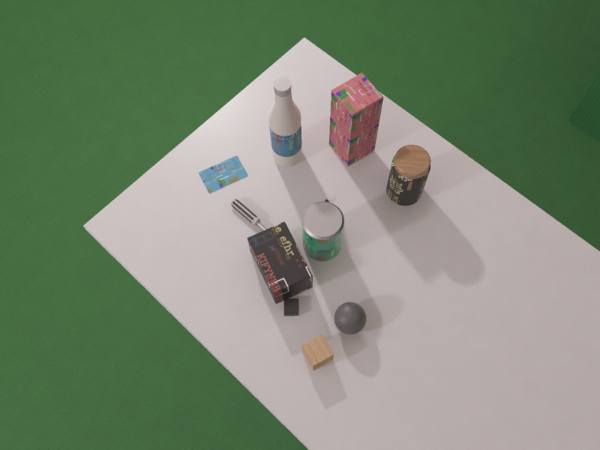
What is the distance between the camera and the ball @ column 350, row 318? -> 42.5 in
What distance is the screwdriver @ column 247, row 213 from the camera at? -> 47.6 in
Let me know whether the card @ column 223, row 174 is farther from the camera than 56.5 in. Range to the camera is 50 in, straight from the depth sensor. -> No
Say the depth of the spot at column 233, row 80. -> 88.1 in
